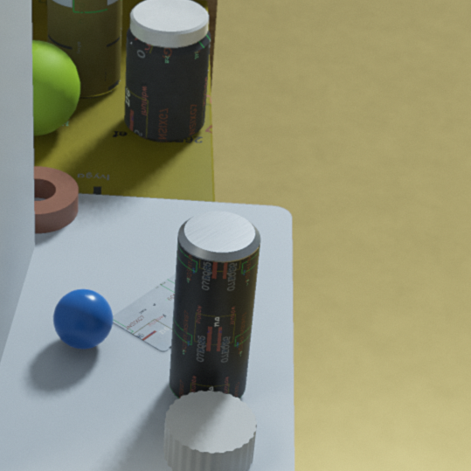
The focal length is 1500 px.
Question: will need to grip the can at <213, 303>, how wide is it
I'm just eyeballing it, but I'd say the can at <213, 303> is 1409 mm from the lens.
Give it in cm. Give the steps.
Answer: Distance from the camera ≈ 97.6 cm
Opposite edges: (174, 303), (253, 308)
Size in pixels = √((253 - 174)² + (308 - 303)²) = 79 px
True size = distance from the camera · size in pixels / focal length = 97.6 · 79 / 1500 = 5.1 cm
